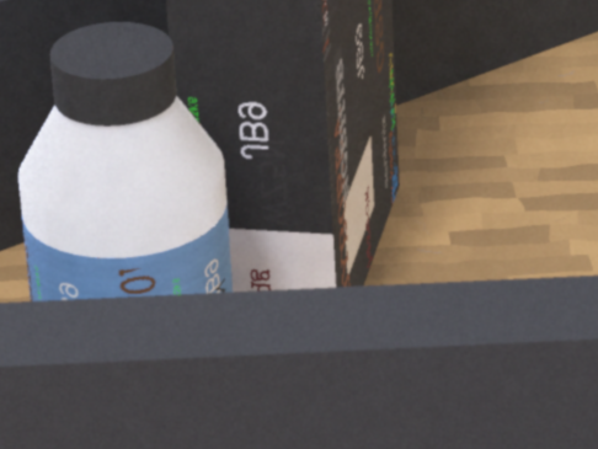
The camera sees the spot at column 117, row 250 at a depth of 99.1 centimetres.
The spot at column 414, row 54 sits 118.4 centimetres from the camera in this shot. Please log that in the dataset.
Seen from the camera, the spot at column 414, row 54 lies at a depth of 118.4 centimetres.
